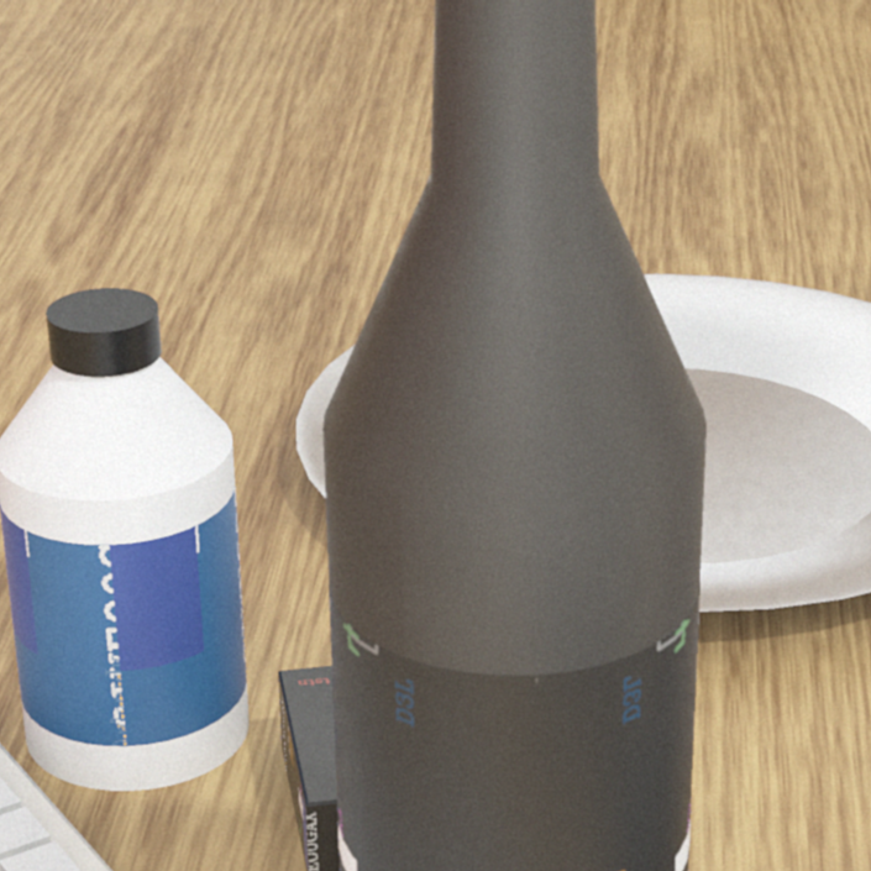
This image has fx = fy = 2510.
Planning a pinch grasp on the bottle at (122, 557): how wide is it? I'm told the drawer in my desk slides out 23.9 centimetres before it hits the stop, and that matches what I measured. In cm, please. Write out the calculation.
Distance from the camera ≈ 69.4 cm
Opposite edges: (4, 548), (237, 529)
Size in the image = sqrt((237 - 4)^2 + (548 - 529)^2) = 234 px
True size = distance from the camera * size in the image / focal length = 69.4 * 234 / 2510 = 6.5 cm
